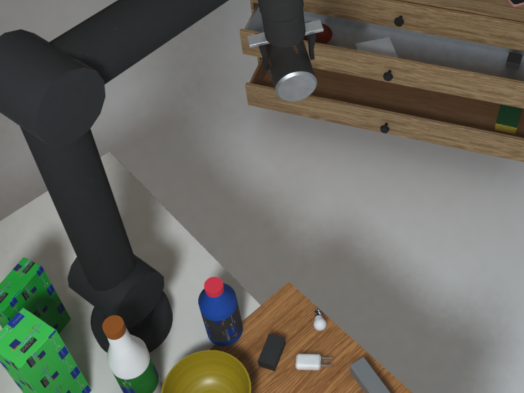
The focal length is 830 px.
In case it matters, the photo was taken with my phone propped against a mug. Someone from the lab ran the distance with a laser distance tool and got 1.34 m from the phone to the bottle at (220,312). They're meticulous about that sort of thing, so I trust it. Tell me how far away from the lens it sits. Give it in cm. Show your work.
Depth ≈ 134.0 cm, as given
There's nothing to calculate: the depth is 134.0 cm.
